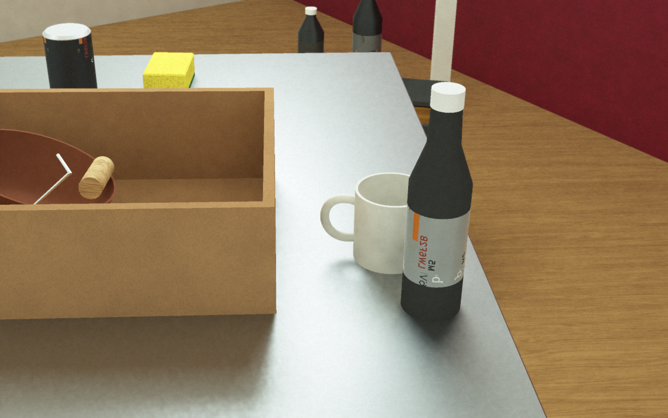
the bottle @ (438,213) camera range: 0.827 meters
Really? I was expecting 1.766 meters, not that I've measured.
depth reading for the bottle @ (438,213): 0.827 meters
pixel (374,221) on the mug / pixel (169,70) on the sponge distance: 0.572 meters
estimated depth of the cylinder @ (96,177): 0.929 meters
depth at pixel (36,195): 1.002 meters
